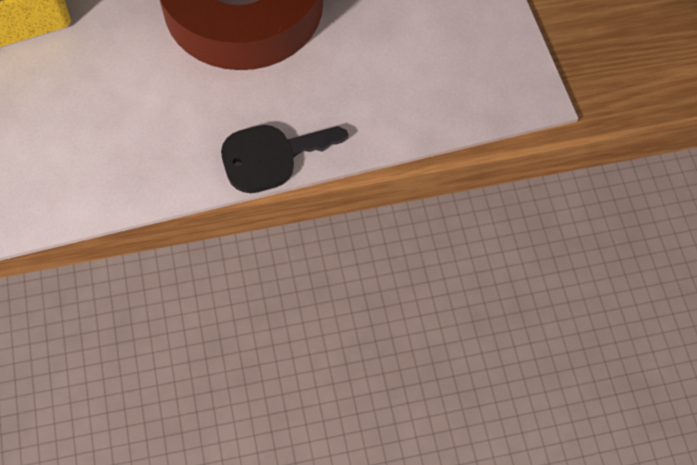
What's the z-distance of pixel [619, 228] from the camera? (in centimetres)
117.8

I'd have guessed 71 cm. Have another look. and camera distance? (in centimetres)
117.8

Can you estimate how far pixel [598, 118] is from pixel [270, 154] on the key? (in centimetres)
13.6

